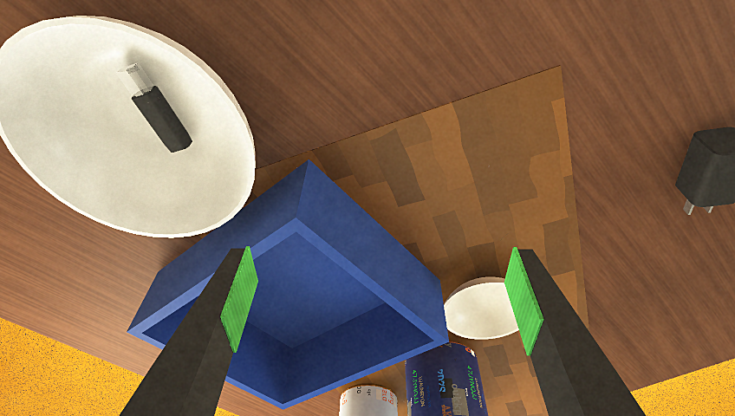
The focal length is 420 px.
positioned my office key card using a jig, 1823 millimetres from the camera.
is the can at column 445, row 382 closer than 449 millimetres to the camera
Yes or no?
Yes

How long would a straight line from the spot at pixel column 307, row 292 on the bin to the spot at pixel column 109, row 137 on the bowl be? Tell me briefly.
Roughly 193 millimetres in a straight line.

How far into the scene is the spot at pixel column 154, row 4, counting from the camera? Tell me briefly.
About 225 millimetres.

